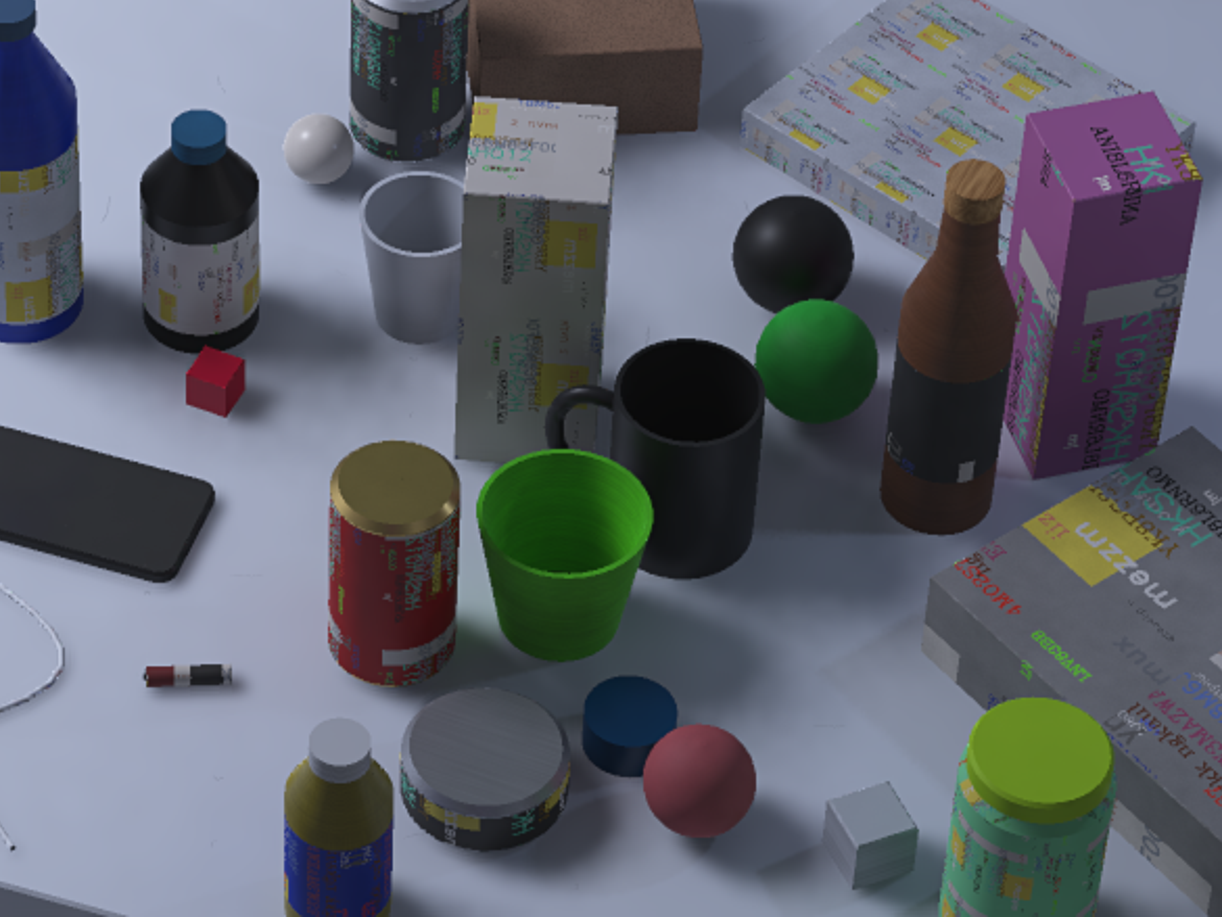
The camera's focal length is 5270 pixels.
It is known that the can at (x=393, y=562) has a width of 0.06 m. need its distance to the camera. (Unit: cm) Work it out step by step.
Real size ≈ 6.0 cm (as stated)
Endpoints: (328, 562), (456, 565)
Size in pixels = √((456 - 328)² + (565 - 562)²) = 128 px
Depth = focal length · real size / size in pixels = 5270 · 6.0 / 128 = 247.0 cm
